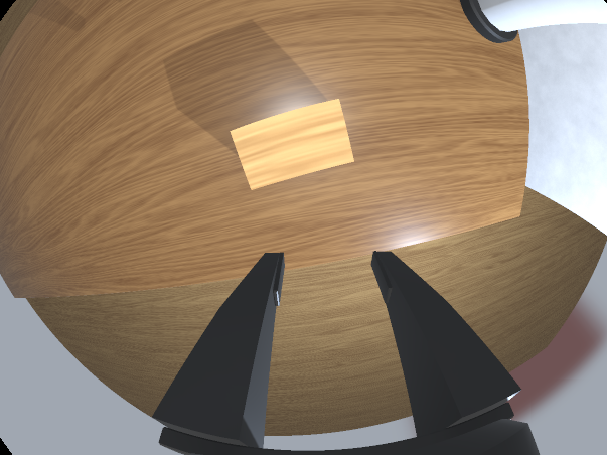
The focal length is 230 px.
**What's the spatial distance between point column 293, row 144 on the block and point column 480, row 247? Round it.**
153 centimeters.

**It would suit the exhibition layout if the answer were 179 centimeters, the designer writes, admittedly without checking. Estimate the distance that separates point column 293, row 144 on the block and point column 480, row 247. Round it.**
153 centimeters.

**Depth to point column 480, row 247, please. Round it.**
118 centimeters.

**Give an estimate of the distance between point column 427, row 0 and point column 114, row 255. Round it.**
53 centimeters.

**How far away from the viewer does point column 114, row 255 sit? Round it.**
28 centimeters.

